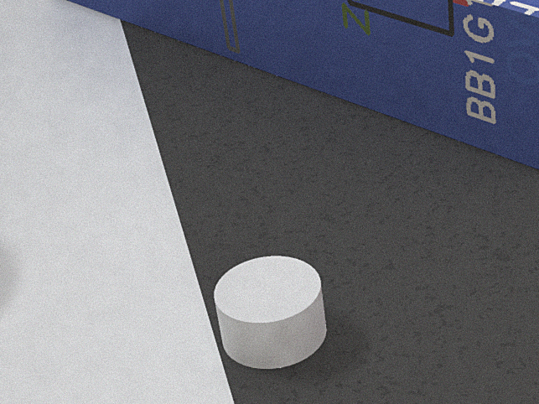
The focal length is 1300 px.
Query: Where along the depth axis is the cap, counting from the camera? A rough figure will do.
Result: About 24 centimetres.
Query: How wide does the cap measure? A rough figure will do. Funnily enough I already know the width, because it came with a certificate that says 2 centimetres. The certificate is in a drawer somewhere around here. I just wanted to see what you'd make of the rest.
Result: The stated value is 2 centimetres.
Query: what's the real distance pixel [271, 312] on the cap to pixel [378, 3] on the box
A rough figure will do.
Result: It comes to 9 centimetres.
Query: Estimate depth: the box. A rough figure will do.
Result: Depth: 31 centimetres.
